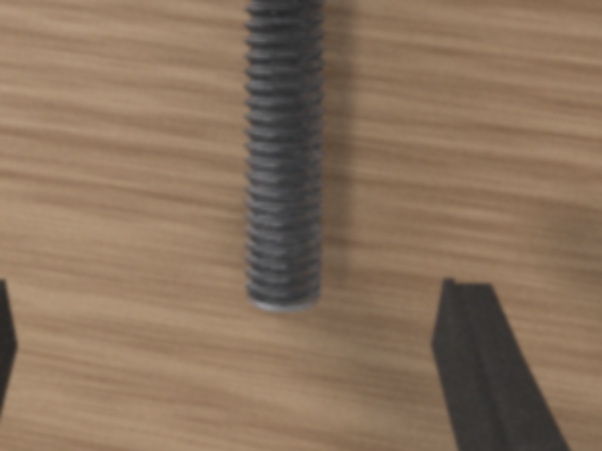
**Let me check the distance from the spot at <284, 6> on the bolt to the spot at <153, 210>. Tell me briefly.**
I'd say 7.3 cm.

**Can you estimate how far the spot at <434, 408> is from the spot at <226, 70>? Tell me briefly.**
About 11.1 cm, straight-line.

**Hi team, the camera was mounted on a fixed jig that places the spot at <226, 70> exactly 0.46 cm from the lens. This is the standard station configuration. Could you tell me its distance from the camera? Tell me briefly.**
It looks closer to 23.3 cm, so I'd double-check that 0.46 cm.

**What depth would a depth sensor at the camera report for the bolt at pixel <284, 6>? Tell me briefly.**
The camera is 20.2 cm from the bolt at pixel <284, 6>.

